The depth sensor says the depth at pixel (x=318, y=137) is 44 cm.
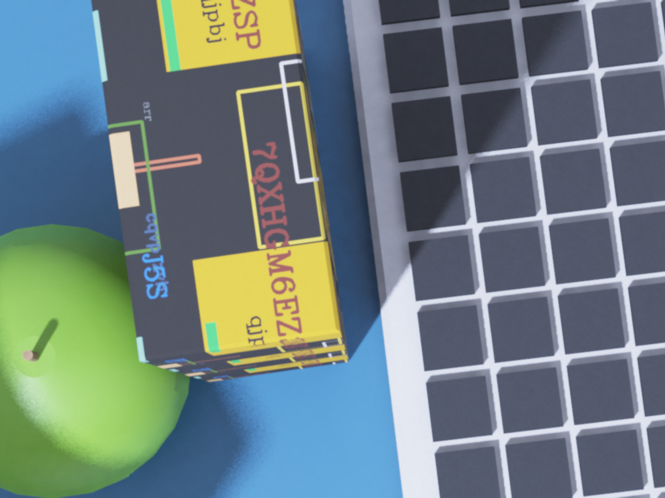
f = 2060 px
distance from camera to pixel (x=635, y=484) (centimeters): 41.9
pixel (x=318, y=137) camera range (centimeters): 44
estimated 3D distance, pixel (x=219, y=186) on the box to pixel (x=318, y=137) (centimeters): 13.8
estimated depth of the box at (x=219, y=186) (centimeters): 30.3
